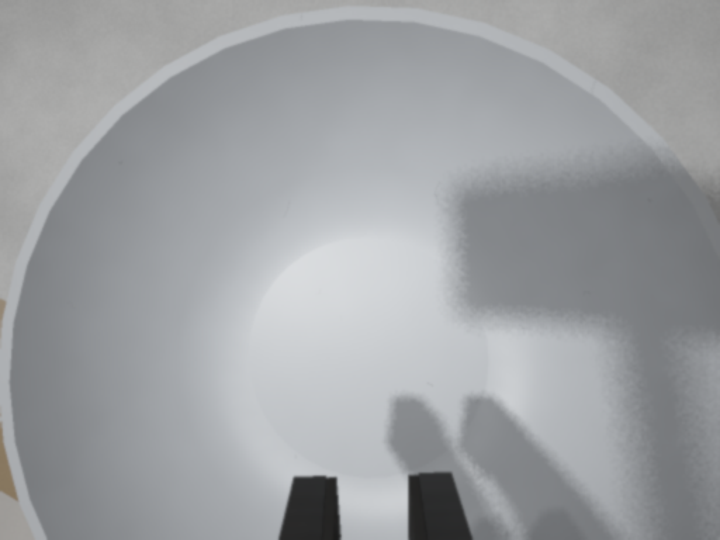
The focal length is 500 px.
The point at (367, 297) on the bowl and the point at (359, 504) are 64 millimeters apart.
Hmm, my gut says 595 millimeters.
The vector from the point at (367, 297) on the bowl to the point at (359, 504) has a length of 64 millimeters.
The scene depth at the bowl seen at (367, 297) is 152 millimeters.
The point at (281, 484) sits 155 millimeters from the camera.
